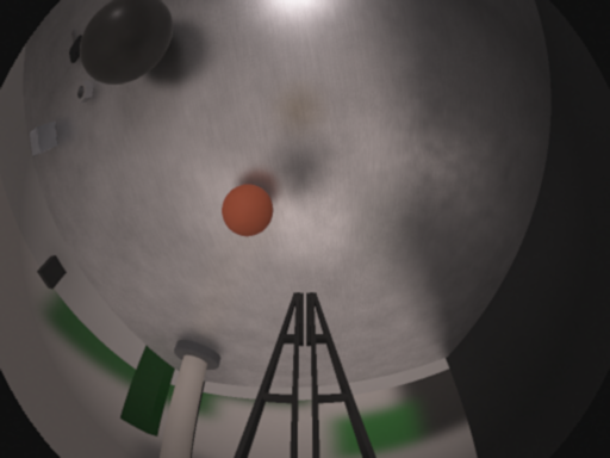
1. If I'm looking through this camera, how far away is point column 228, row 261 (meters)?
~0.19 m
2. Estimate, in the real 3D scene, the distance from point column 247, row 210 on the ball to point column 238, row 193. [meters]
~0.013 m
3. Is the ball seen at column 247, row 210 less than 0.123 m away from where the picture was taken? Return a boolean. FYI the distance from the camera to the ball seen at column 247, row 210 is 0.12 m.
true
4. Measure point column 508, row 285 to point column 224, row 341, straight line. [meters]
~0.461 m
